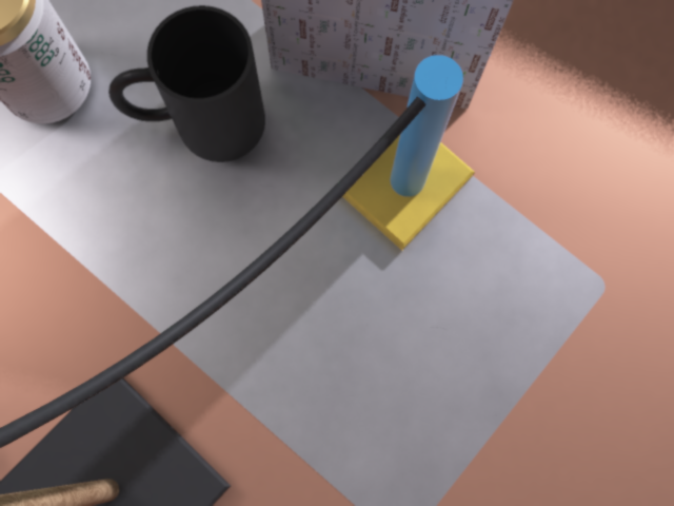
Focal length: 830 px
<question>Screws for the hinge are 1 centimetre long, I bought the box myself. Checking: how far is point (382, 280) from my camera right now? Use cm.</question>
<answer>Approximately 62.7 cm.</answer>
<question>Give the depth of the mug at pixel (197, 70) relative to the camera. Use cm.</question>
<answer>Approximately 63 cm.</answer>
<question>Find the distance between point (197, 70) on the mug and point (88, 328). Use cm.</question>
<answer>Approximately 21.1 cm.</answer>
